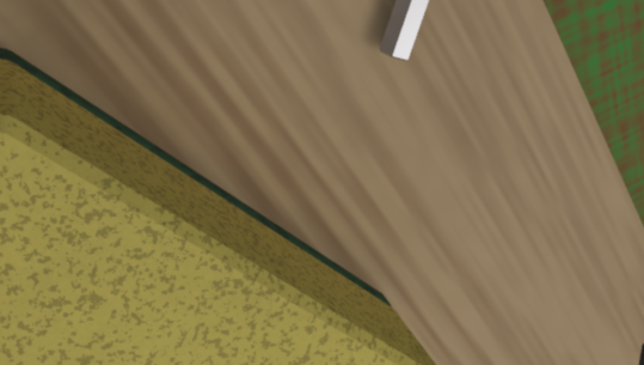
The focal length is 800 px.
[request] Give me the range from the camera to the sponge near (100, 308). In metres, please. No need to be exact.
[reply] Around 0.13 m
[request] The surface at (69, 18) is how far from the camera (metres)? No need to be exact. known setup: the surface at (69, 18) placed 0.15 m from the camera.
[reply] 0.15 m
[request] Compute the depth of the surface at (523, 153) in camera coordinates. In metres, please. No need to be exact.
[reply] Around 0.2 m
